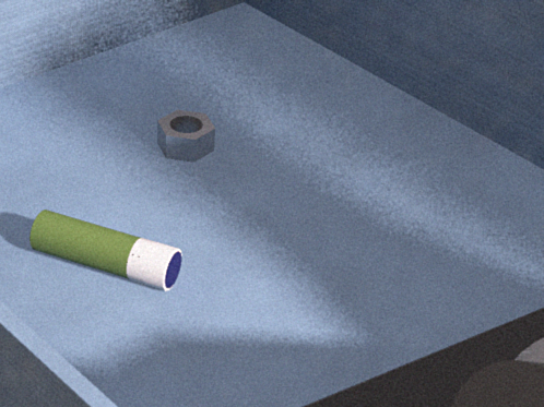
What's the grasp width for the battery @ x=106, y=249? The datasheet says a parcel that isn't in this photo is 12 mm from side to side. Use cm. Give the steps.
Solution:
Distance from the camera ~ 45.0 cm
Edge pixels: (99, 269), (111, 229)
Size in pixels = sqrt((111 - 99)**2 + (269 - 229)**2) = 42 px
Focal length ~ 1370 px
Actual size = distance from the camera * size in pixels / focal length = 45.0 * 42 / 1370 = 1.4 cm
